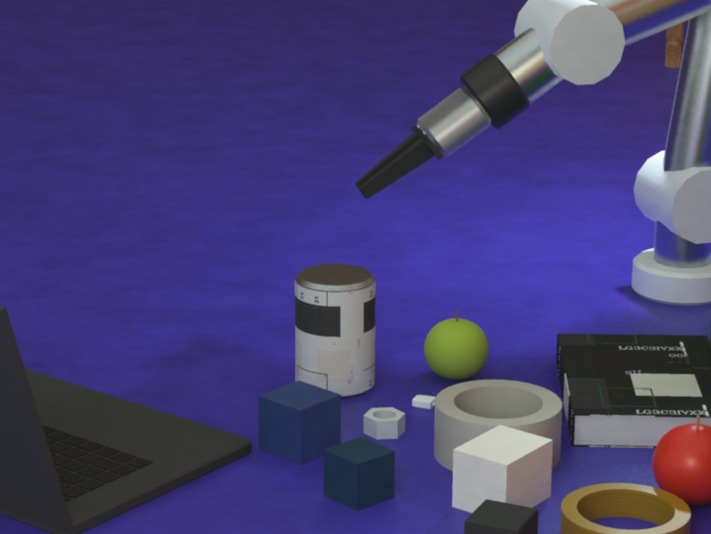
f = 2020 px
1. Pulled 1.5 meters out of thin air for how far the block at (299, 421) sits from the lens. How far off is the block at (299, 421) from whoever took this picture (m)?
1.7
